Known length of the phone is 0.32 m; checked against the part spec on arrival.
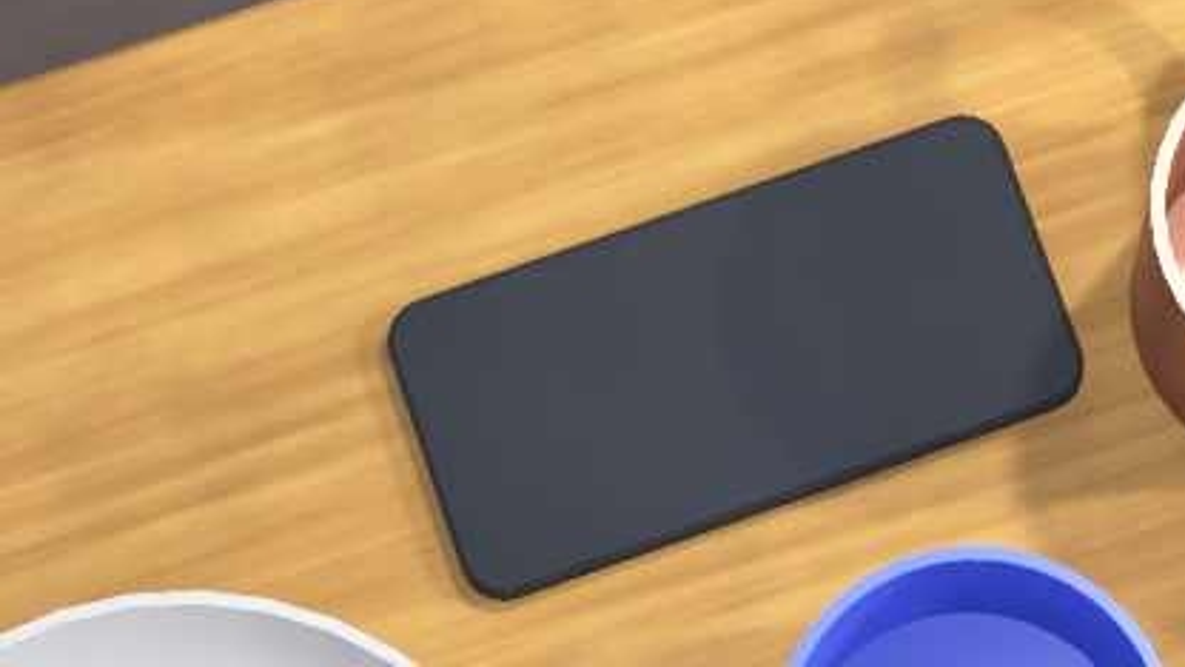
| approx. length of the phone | 0.32 m |
